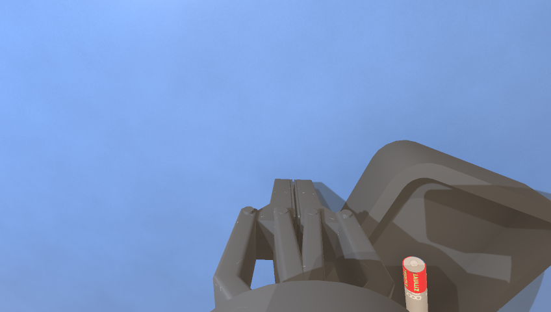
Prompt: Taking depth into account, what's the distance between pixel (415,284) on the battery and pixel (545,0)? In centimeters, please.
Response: 16.9 centimetres.

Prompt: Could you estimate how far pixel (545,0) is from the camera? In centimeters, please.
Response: 12 centimetres.

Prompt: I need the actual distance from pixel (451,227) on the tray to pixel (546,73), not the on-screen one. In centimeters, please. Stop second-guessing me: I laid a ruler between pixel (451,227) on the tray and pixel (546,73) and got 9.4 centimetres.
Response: 9.4 centimetres.

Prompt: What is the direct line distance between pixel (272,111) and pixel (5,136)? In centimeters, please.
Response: 15.6 centimetres.

